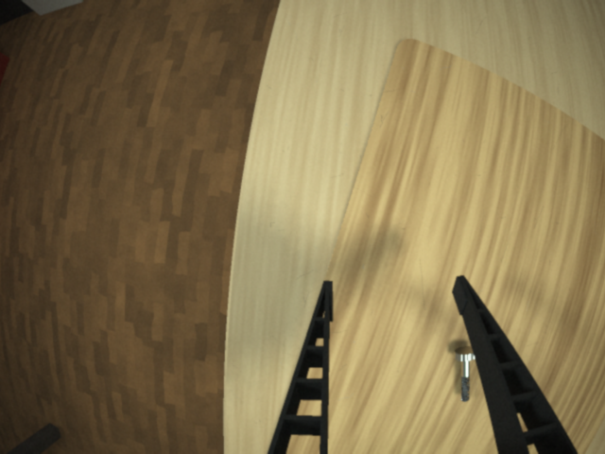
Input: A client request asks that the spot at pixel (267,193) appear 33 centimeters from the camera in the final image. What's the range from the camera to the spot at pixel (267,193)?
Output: ~19.1 centimeters
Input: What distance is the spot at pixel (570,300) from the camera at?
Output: ~17.5 centimeters
